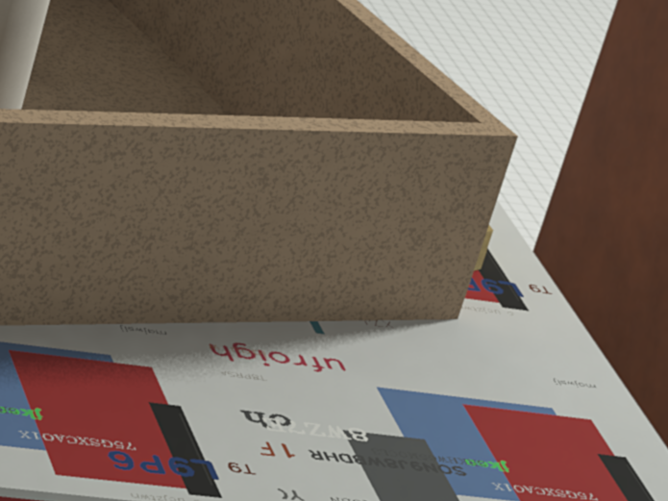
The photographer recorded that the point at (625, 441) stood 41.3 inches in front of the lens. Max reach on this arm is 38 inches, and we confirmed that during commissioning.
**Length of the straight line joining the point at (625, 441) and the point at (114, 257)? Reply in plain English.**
Straight line: 6.8 inches.

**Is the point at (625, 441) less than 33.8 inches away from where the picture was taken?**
No.

